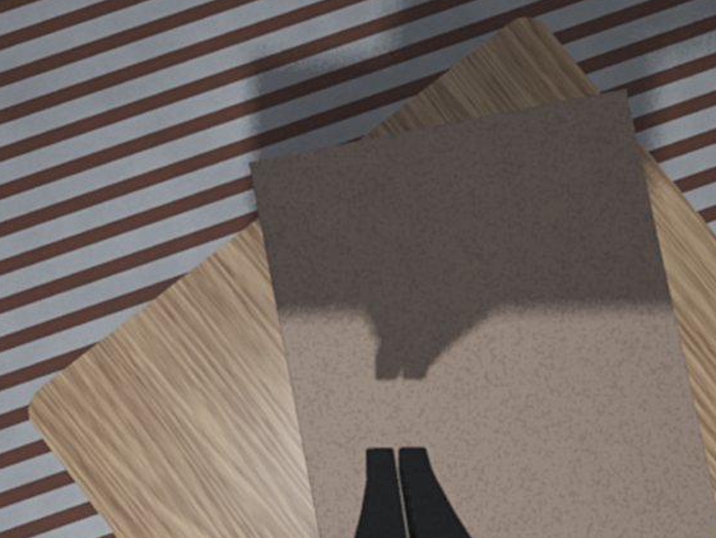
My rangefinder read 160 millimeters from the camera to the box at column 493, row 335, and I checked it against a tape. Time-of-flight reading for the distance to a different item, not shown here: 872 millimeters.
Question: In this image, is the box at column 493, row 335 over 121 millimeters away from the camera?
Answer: Yep.

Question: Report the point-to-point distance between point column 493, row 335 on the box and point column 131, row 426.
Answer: 188 millimeters.

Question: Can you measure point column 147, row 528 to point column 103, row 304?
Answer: 117 millimeters.

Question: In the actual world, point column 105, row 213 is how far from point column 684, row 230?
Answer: 304 millimeters.

